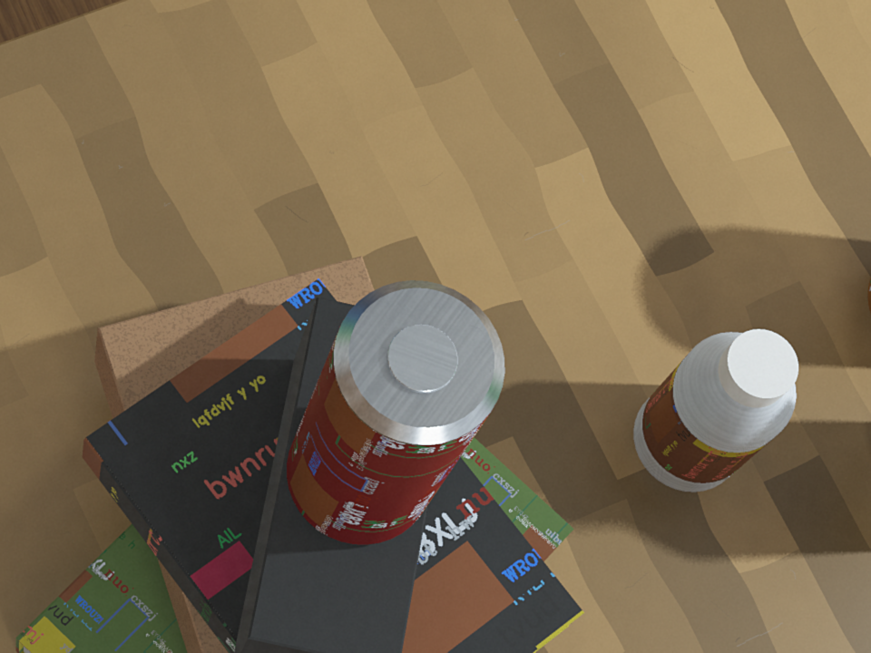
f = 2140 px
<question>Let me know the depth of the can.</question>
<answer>0.642 m.</answer>
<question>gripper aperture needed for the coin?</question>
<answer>0.021 m.</answer>
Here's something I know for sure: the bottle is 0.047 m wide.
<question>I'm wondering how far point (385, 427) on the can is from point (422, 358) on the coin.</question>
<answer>0.023 m.</answer>
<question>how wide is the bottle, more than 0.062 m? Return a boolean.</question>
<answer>False</answer>
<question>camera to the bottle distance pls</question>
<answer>0.858 m.</answer>
